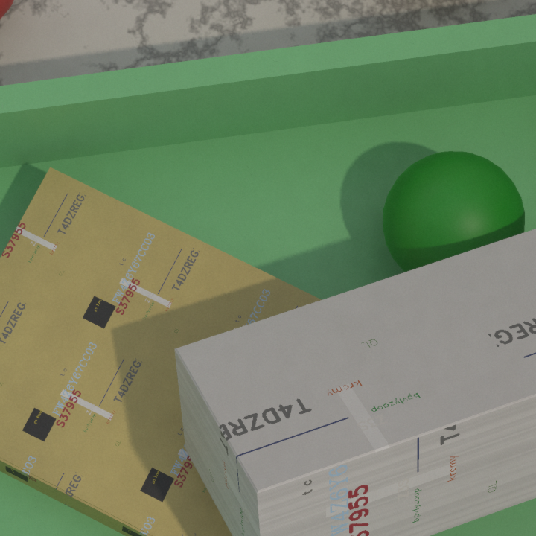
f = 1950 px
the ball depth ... 90 cm
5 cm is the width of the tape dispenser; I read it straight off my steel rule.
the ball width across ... 6 cm
